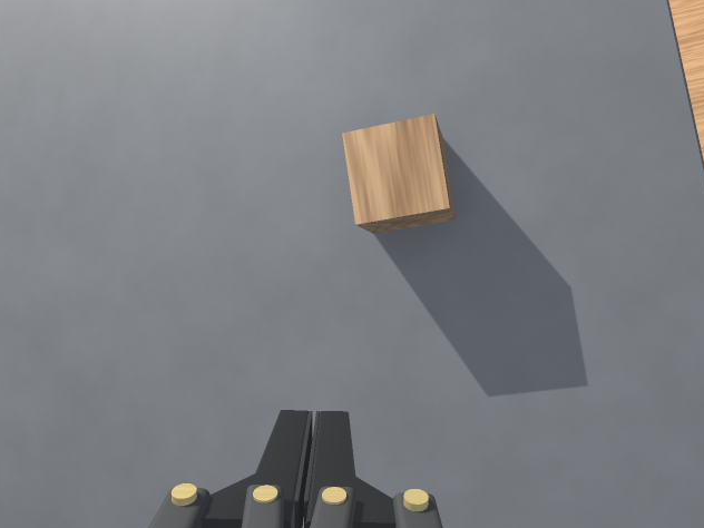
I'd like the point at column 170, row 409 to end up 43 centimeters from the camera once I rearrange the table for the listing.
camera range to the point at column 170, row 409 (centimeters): 46.5
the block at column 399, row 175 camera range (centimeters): 37.7
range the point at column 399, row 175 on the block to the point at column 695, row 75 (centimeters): 98.3
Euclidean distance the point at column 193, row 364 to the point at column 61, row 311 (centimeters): 11.9
